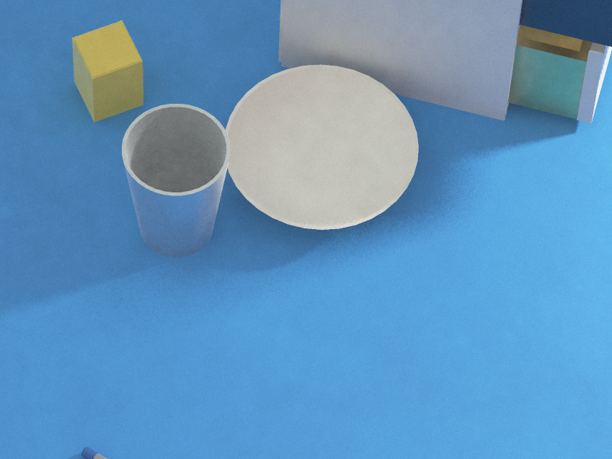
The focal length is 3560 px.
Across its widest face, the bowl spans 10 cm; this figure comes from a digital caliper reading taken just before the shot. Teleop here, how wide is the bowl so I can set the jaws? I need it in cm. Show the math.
Actual size = 10.0 cm, as given
Answer: 10.0 cm
